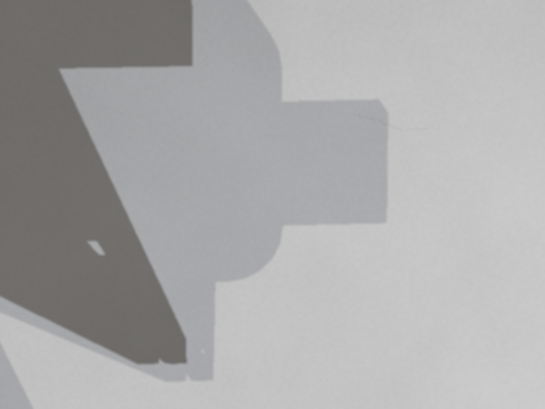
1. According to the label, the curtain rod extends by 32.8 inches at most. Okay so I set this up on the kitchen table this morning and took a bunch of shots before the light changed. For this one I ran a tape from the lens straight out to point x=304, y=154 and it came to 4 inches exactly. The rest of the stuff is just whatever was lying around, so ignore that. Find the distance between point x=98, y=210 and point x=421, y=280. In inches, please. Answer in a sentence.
I get 2.1 inches.
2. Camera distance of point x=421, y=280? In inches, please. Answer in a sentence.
It's 4.2 inches away.
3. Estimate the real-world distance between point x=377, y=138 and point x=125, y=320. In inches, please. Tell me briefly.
1.9 inches
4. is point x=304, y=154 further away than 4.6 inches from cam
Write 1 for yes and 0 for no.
0
